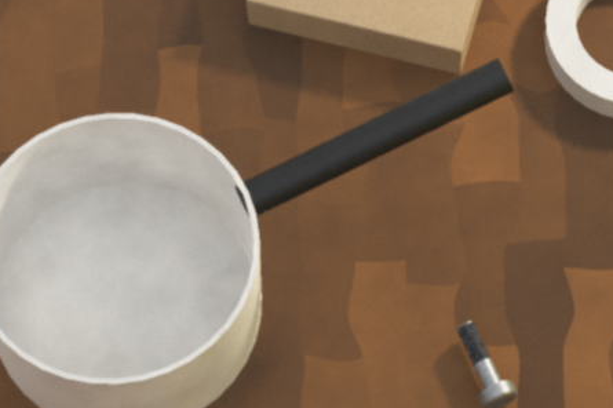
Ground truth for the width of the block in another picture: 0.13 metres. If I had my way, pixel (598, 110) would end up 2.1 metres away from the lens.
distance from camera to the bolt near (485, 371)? roughly 1.9 metres
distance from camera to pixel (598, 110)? roughly 2 metres
